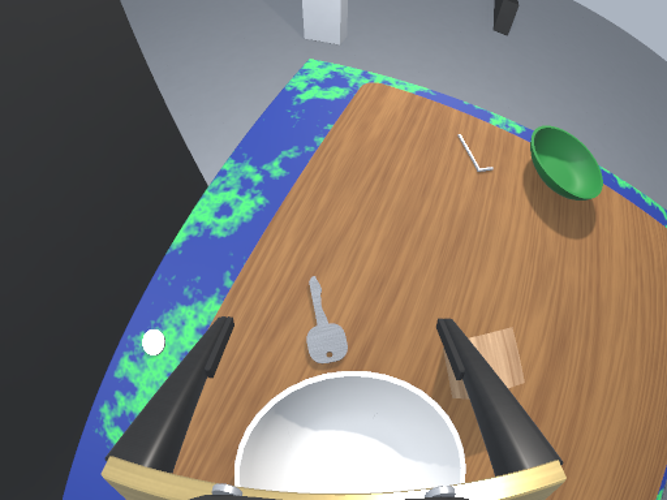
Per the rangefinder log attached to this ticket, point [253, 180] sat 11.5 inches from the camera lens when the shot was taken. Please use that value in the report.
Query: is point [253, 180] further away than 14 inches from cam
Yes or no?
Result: No.
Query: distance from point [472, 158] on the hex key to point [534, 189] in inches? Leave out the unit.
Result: 3
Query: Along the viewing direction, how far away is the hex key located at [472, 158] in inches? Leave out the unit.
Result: 11.8
